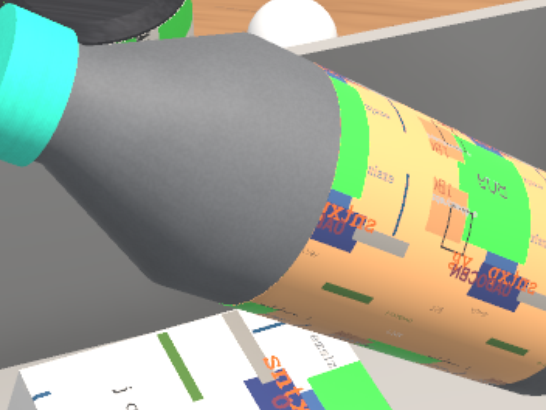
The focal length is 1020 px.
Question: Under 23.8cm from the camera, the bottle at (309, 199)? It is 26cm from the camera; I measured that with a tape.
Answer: No

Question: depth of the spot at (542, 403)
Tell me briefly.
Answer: It's 43.2cm away.

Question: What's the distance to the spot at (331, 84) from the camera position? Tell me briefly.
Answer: 27.6cm from the camera.

